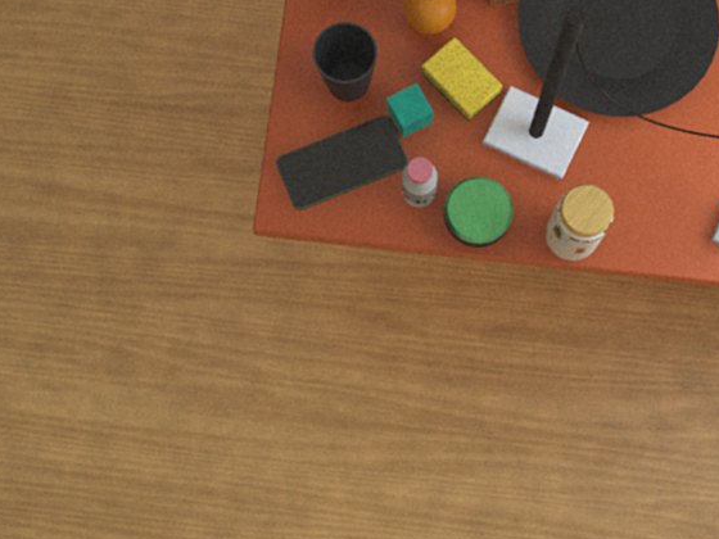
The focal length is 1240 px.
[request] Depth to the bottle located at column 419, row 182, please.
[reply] approximately 1.48 m
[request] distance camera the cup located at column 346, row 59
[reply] approximately 1.6 m
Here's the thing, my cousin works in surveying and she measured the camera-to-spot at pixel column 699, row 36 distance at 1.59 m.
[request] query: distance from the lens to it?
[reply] 1.59 m
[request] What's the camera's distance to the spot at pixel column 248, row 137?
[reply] approximately 2.25 m
